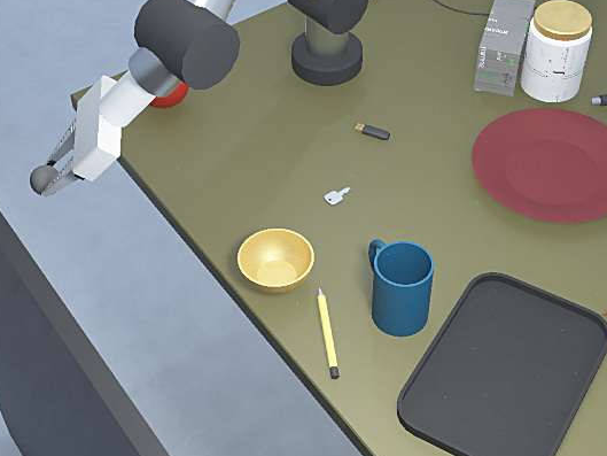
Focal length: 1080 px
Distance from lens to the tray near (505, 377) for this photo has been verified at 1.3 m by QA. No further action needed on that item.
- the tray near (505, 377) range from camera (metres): 1.3
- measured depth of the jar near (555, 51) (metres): 1.55
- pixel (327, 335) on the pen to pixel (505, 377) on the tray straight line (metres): 0.22
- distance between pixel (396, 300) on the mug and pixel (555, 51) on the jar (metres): 0.49
